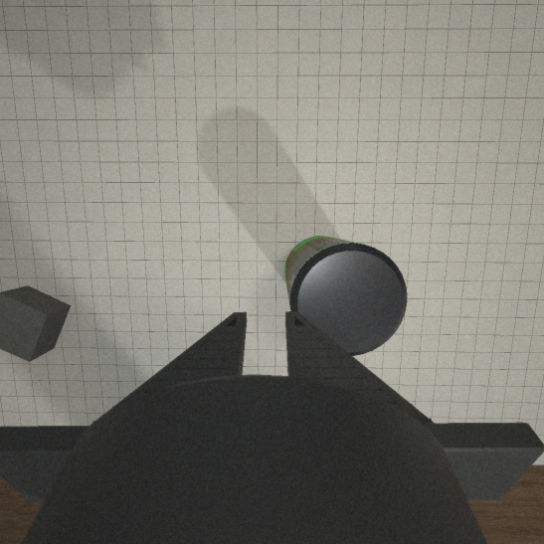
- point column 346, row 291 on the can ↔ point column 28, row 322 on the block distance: 28 cm
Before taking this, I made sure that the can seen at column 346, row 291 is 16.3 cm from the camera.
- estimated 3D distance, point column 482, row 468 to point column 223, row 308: 24.7 cm
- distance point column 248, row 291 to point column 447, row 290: 19.2 cm
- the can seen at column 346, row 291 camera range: 16.3 cm
